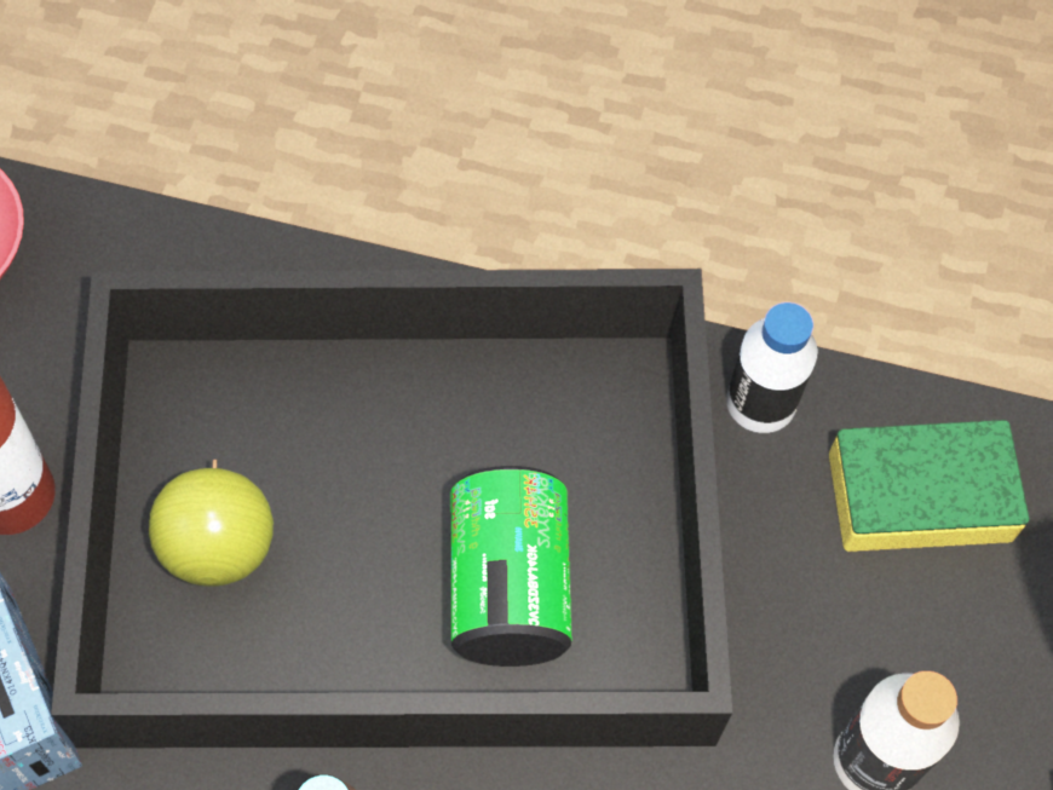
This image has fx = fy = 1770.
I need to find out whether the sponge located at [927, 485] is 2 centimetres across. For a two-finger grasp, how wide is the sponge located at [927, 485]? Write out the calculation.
Distance from the camera ≈ 114.5 cm
Endpoints: (925, 425), (932, 546)
Size in the image = √((932 − 925)² + (546 − 425)²) = 121 px
Physical size = distance from the camera × size in the image / focal length = 114.5 × 121 / 1770 = 7.8 cm
